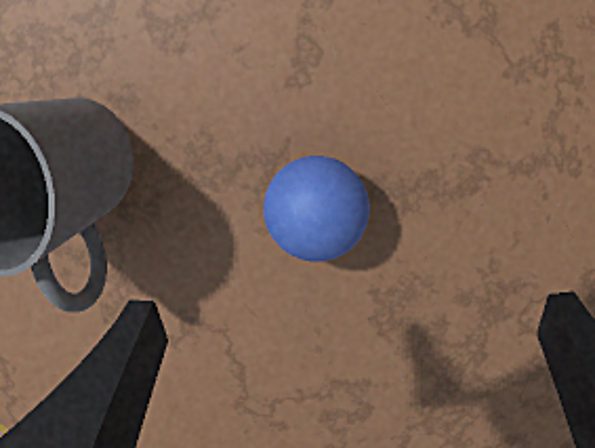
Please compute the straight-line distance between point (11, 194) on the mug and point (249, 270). 152 mm
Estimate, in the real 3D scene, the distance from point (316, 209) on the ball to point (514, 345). 190 mm
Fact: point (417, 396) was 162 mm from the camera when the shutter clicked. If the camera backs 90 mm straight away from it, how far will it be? 252 mm
